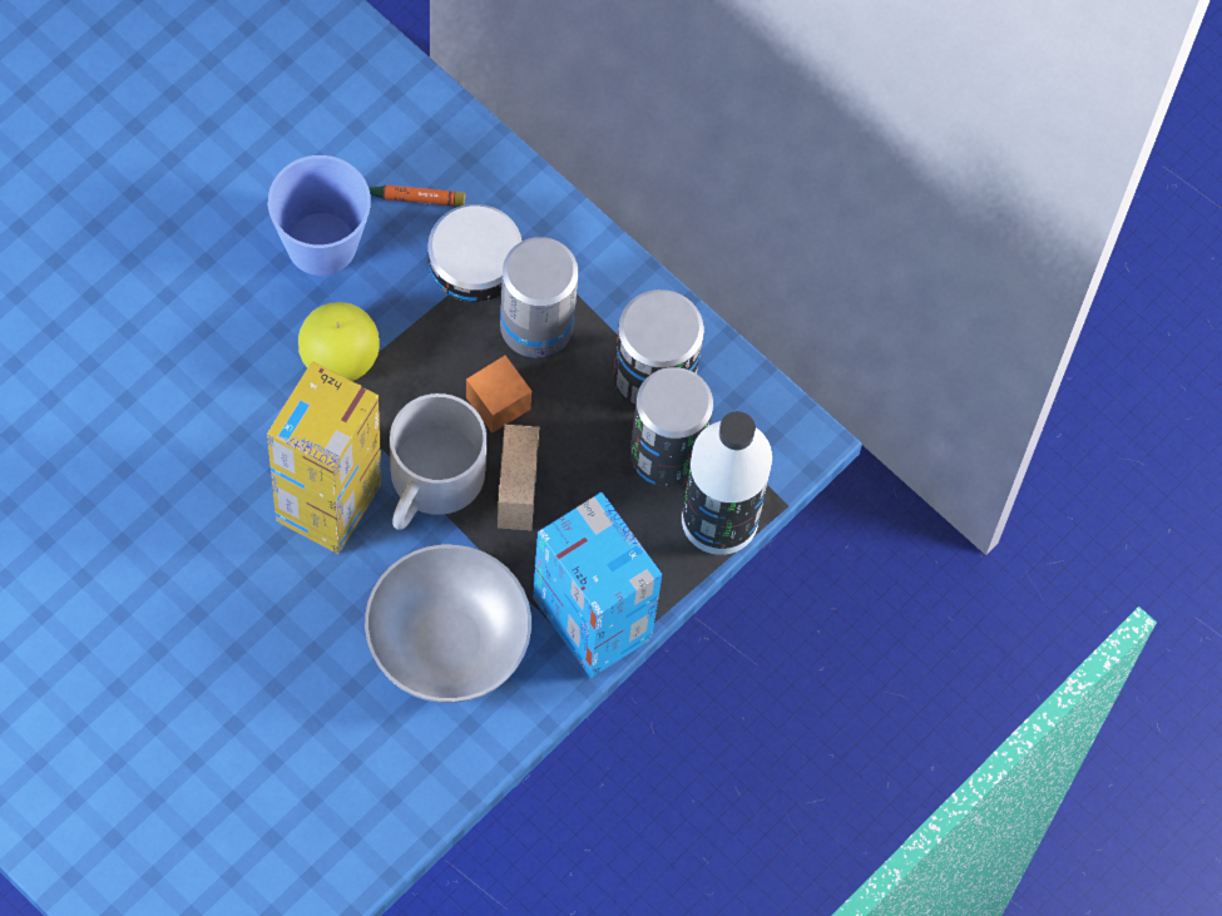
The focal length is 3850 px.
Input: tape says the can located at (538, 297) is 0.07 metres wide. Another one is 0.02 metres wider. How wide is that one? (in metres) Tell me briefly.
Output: That comes to 0.09 metres.
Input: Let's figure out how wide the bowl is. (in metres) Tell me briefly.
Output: 0.15 metres
